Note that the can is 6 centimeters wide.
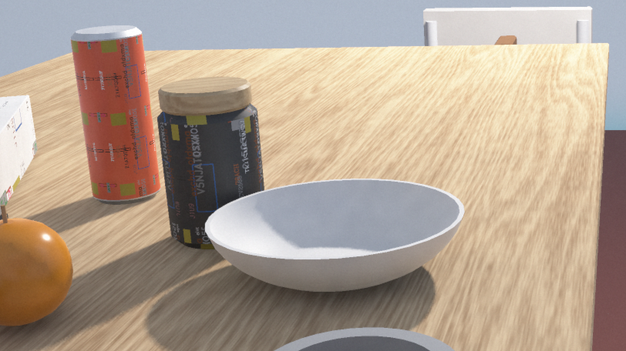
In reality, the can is 6 centimeters wide.
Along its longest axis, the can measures 16 centimeters.
